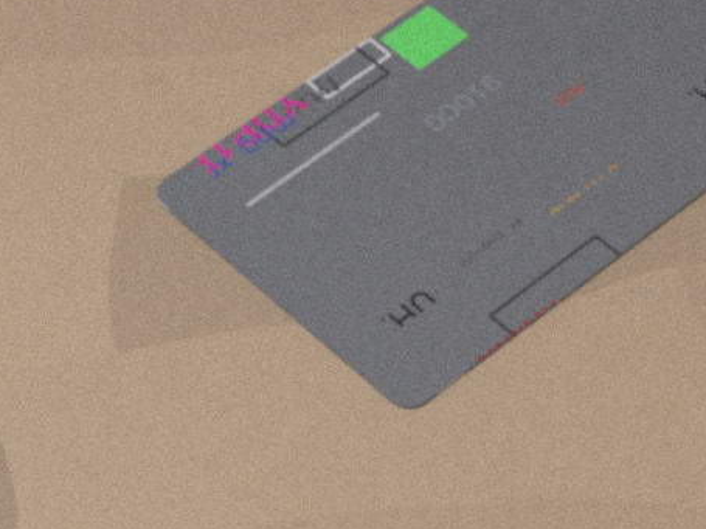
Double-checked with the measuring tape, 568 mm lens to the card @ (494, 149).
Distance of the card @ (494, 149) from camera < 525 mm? No.
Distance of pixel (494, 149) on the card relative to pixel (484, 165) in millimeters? Approx. 4 mm.
